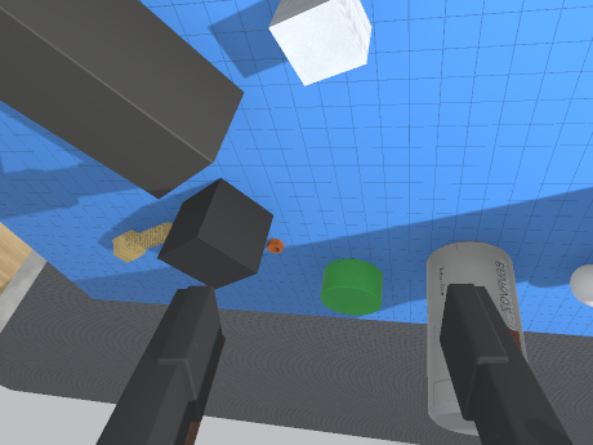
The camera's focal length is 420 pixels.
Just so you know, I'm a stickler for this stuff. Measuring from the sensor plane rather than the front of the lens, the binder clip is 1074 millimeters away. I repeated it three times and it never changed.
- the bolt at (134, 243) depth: 384 millimeters.
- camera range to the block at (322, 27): 171 millimeters.
